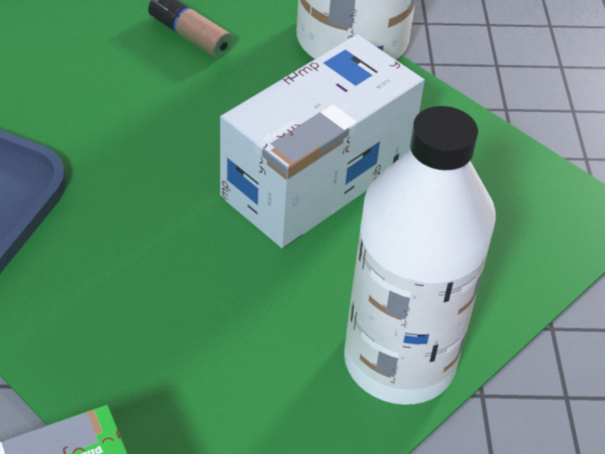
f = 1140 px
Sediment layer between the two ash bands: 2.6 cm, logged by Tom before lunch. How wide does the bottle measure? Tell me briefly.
Around 6.3 cm, I'd say.
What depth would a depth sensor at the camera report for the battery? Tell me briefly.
83.9 cm, roughly.
